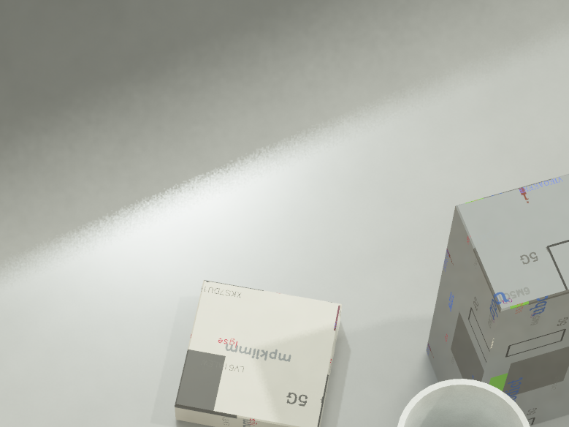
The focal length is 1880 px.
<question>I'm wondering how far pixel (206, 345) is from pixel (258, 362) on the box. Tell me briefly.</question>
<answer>0.031 metres</answer>
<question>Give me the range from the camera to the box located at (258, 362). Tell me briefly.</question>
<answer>Roughly 1.028 metres.</answer>
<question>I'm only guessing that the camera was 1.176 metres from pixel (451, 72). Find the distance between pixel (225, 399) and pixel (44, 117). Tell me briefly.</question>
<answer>About 0.223 metres.</answer>
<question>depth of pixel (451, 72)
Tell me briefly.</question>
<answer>Estimated at 1.147 metres.</answer>
